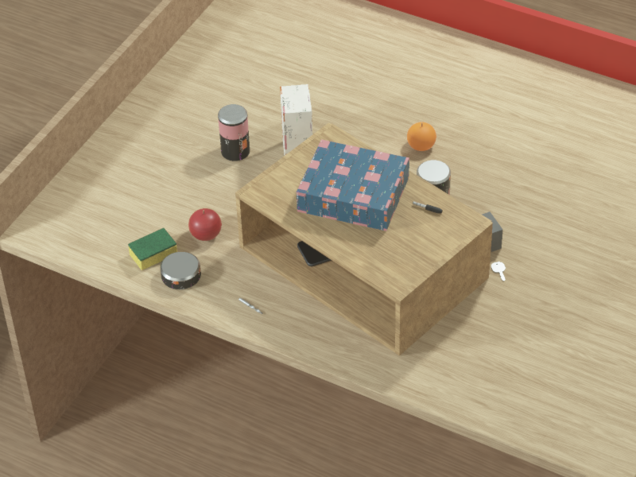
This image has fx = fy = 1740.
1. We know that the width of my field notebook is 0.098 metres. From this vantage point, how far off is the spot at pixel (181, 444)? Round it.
about 4.3 metres
